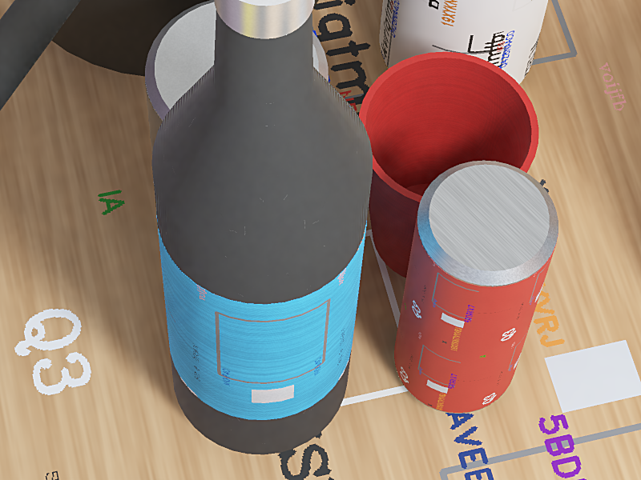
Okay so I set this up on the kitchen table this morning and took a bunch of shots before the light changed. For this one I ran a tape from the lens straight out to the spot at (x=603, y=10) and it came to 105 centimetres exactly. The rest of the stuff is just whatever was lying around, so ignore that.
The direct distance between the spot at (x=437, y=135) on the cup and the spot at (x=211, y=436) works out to 19 centimetres.
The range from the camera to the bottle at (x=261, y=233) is 72 centimetres.
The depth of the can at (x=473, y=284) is 80 centimetres.
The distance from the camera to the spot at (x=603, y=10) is 105 centimetres.
